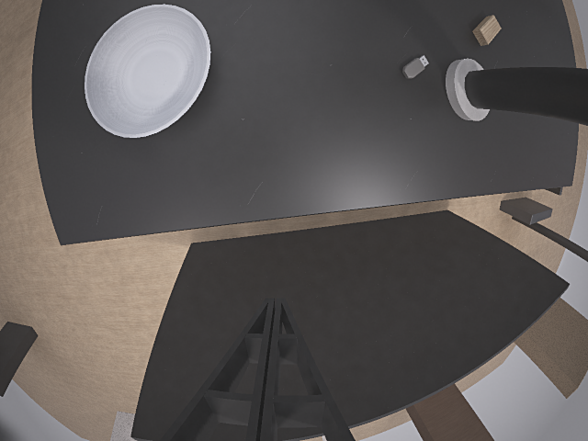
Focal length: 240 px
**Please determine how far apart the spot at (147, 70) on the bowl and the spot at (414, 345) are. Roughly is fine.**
Approx. 0.64 m.

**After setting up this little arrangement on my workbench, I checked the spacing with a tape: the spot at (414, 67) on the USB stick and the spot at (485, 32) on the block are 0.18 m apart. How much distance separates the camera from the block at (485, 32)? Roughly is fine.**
Approx. 0.2 m.

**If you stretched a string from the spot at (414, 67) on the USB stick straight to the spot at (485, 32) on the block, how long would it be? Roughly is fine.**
0.18 m.

